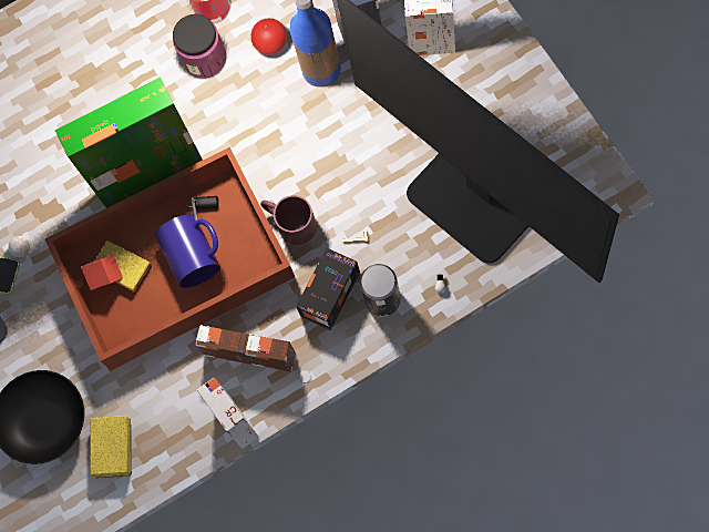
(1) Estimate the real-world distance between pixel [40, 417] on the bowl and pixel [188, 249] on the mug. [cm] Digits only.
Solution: 41
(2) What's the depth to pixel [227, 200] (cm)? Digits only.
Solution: 279
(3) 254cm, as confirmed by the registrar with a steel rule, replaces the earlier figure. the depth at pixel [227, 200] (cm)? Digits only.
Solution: 254
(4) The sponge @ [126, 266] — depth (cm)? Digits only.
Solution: 250
